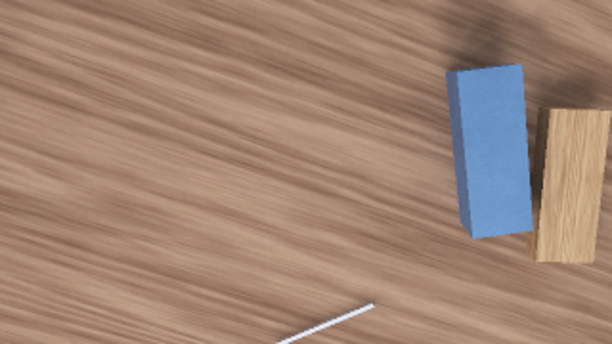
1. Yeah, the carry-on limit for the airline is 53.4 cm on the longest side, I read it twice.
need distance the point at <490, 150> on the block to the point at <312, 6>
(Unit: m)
0.135 m
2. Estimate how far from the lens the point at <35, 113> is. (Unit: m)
0.381 m
